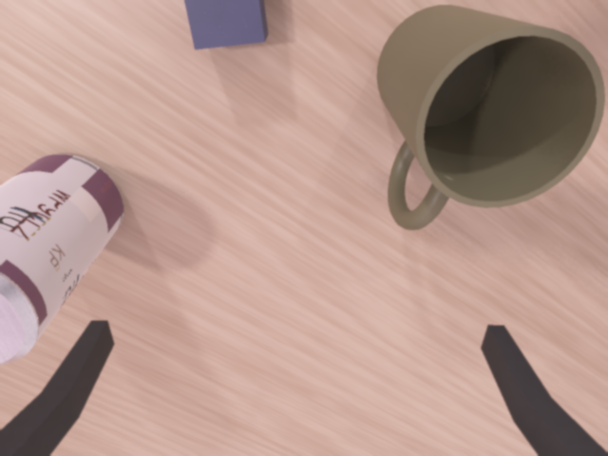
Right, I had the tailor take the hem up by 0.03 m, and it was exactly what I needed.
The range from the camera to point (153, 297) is 0.35 m.
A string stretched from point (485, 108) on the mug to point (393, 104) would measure 0.07 m.
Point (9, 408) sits 0.41 m from the camera.
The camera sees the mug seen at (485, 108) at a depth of 0.26 m.
